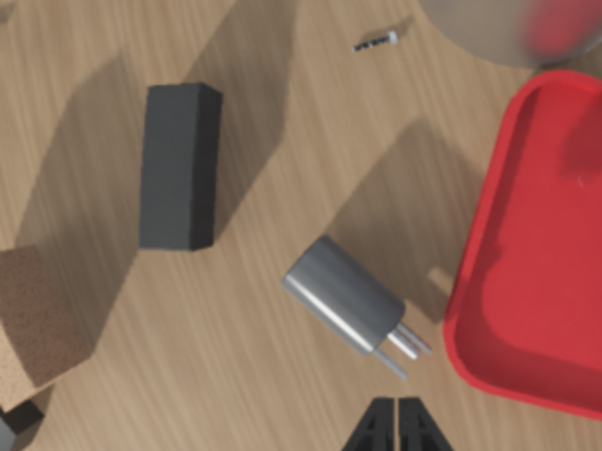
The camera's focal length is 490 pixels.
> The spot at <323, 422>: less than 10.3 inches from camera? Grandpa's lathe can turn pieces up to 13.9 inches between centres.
yes
